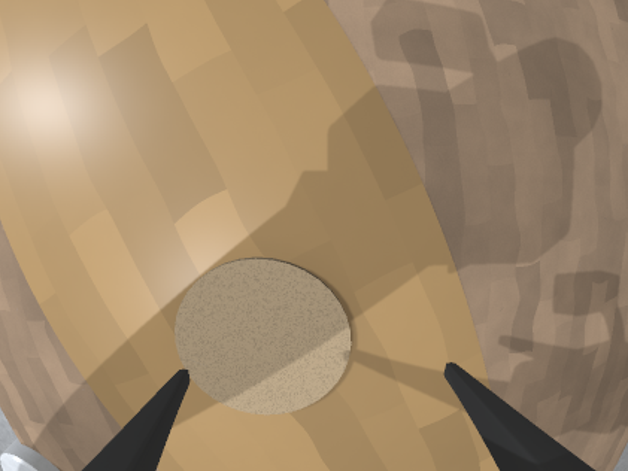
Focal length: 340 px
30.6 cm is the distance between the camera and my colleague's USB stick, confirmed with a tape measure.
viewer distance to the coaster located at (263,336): 16.7 cm.
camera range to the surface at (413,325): 17.4 cm.
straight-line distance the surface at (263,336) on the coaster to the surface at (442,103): 15.2 cm.
